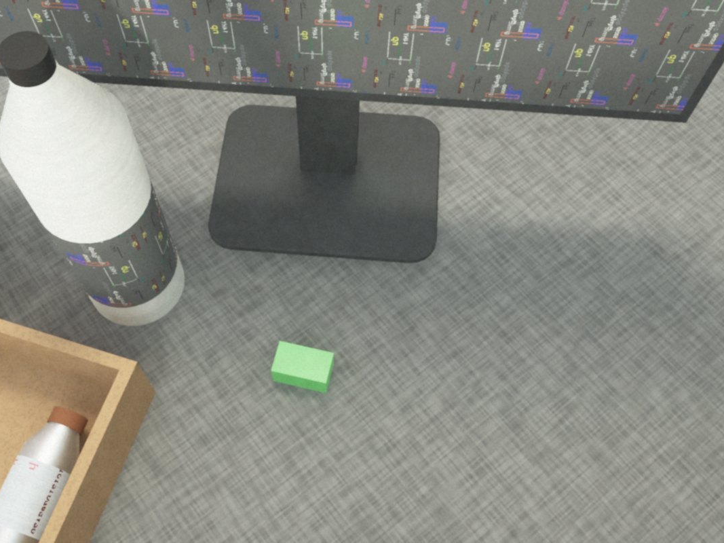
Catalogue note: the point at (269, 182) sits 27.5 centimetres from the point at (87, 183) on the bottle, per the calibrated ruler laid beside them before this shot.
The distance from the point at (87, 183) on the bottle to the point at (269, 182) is 27.5 centimetres.
